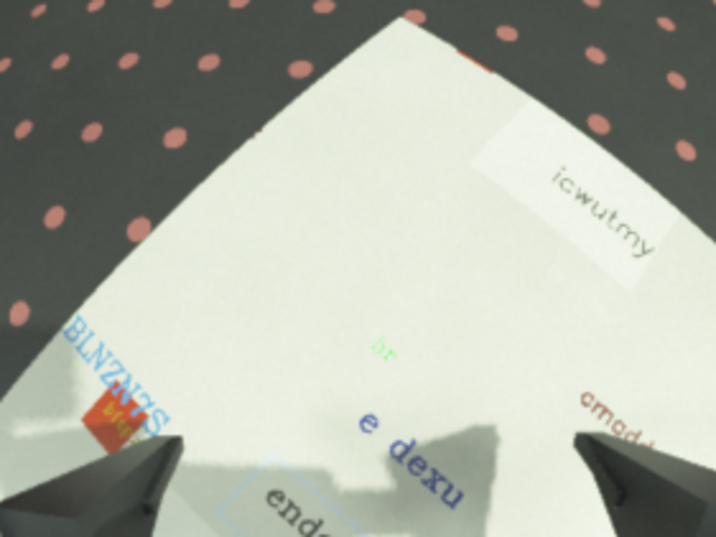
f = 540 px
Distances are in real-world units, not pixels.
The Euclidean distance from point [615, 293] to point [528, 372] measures 4.3 cm.
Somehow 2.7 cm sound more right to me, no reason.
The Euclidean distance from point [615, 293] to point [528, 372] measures 4.3 cm.
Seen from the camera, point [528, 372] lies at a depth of 16.1 cm.
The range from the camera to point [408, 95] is 20.1 cm.
